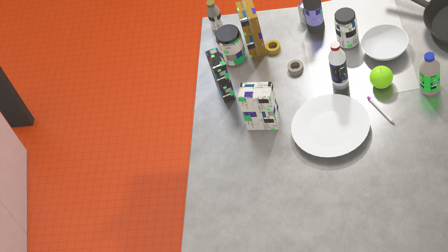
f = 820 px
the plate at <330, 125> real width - 0.24 m.
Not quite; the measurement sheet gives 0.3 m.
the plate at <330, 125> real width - 0.3 m.
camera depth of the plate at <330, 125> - 3.16 m.
